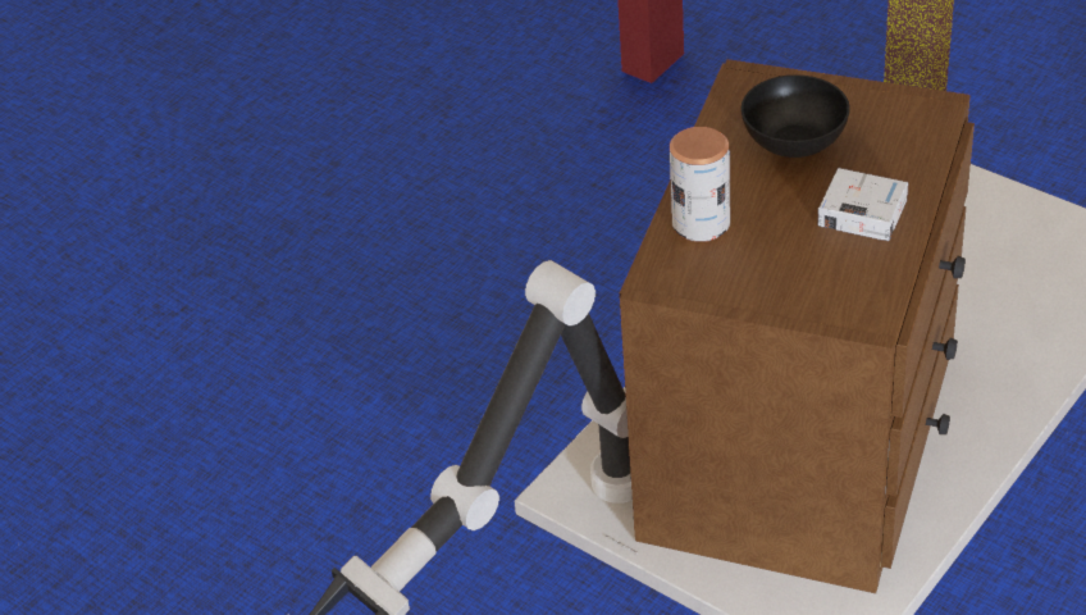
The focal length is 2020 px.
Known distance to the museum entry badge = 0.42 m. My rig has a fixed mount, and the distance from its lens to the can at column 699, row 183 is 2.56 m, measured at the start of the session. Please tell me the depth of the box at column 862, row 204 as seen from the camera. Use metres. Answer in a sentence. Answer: It's 2.62 m away.
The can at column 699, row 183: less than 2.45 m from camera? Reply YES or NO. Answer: NO
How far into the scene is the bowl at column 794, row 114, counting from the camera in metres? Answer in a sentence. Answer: That's 2.79 m.
